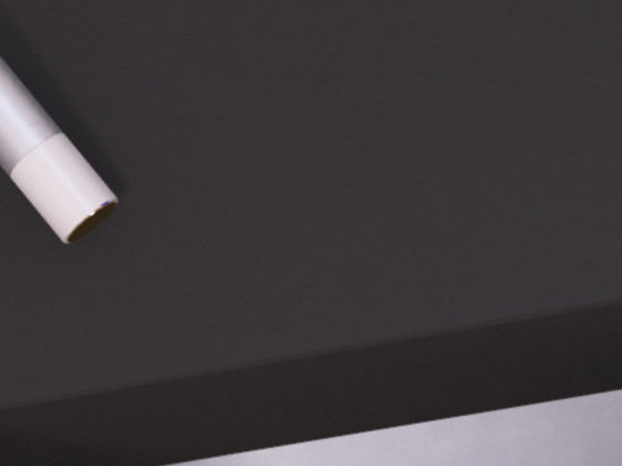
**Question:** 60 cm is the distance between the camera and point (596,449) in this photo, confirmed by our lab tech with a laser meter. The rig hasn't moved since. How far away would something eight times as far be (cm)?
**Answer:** 480

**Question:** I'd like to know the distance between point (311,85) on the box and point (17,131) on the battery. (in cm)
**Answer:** 6.2

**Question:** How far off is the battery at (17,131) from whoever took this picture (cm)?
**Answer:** 52.2

